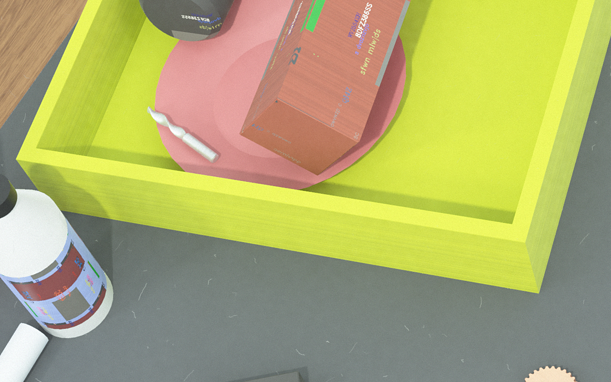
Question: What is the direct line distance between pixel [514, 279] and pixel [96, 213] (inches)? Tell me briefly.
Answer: Estimated: 13.4 inches.

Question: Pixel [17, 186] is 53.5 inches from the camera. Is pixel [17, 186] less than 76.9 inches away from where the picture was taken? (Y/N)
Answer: Y

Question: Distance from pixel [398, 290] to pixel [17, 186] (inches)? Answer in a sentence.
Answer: It comes to 13.3 inches.

